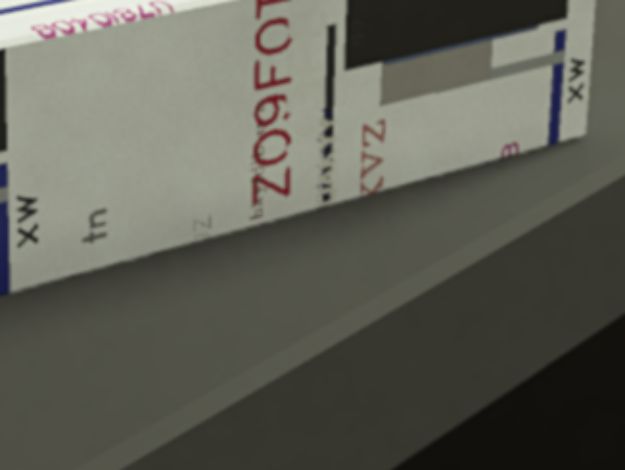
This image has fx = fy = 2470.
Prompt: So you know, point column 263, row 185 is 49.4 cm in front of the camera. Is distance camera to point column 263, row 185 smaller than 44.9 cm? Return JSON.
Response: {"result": false}

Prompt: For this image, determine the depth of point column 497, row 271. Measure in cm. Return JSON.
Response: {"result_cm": 50}

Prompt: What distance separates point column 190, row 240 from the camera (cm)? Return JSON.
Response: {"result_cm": 48.7}

